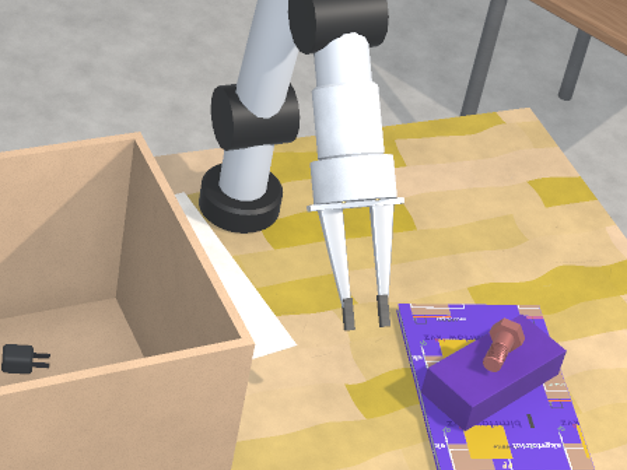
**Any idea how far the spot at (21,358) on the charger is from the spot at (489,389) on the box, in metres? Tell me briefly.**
Close to 0.47m.

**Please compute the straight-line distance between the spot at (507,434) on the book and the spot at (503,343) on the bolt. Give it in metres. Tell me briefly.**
0.09m or so.

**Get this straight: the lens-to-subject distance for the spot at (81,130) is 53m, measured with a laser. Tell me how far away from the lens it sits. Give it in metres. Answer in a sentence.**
53m can't be right. It looks like about 3.19m.

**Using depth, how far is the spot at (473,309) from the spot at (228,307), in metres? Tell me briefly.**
Looks like 0.44m.

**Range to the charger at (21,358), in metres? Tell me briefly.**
Approximately 1.77m.

